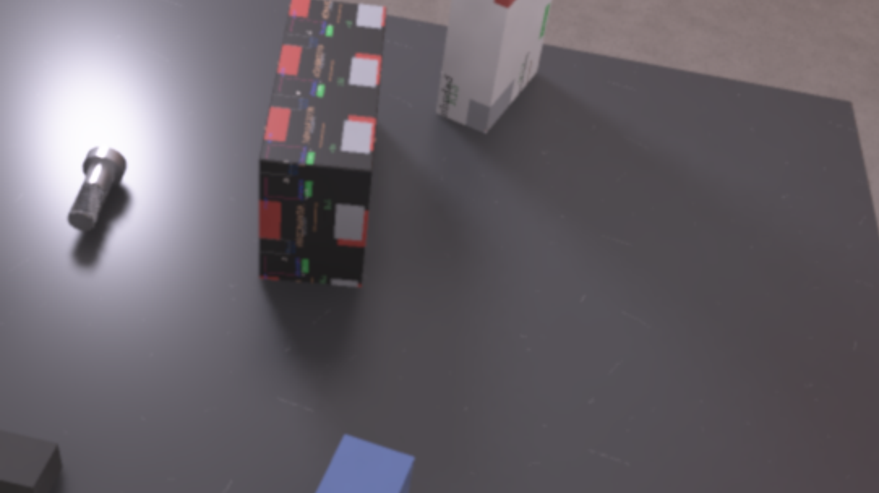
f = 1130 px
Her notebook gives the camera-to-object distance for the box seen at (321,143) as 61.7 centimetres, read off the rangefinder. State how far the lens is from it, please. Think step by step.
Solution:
Distance = 61.7 cm (from the question)
So the depth is 61.7 cm.
